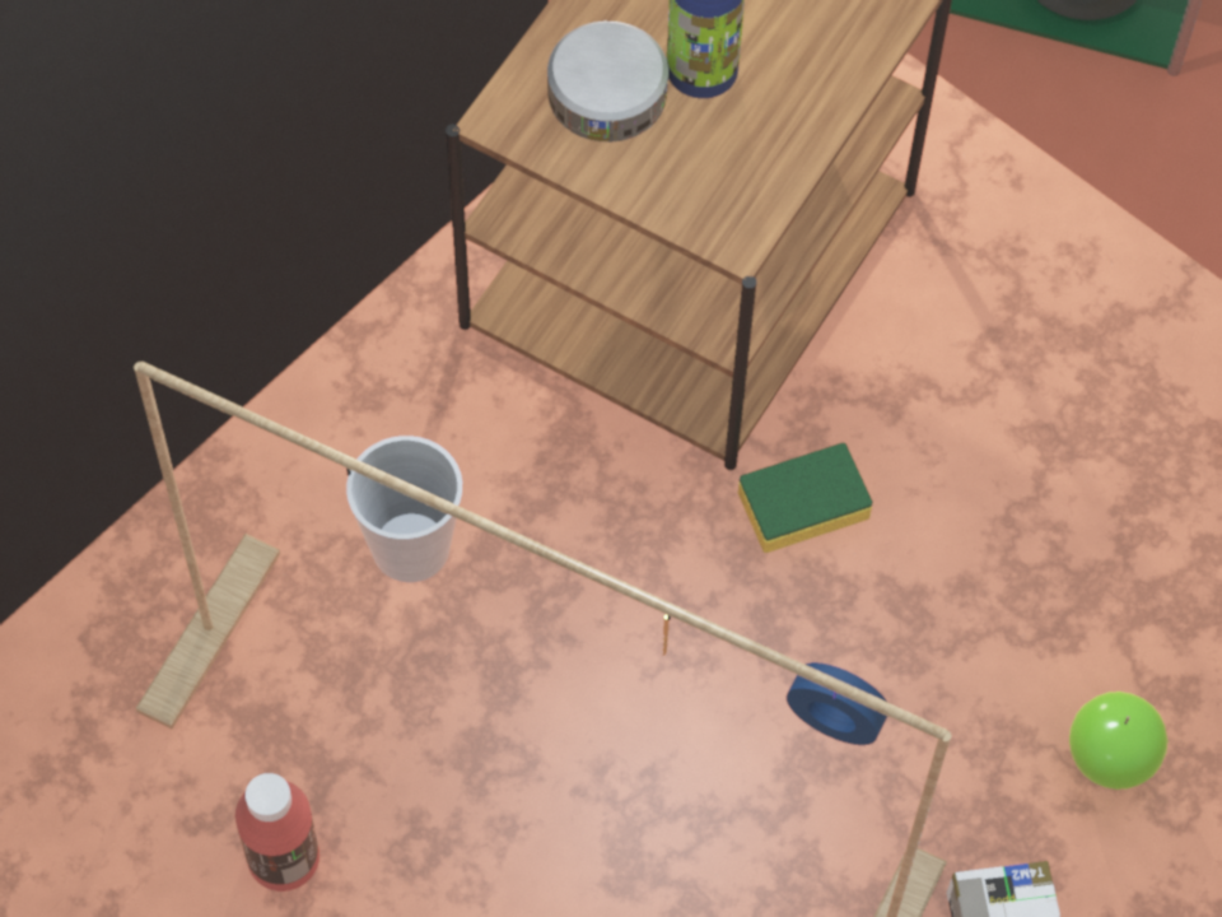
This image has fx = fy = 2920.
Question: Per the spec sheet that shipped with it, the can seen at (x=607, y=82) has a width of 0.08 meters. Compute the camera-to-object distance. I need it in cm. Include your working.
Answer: Physical size = 8.0 cm (your figure)
Opposite edges: (547, 82), (667, 82)
Size in the image = 667 - 547 = 120 px
Depth = focal length · physical size / size in the image = 2920 · 8.0 / 120 = 194.7 cm
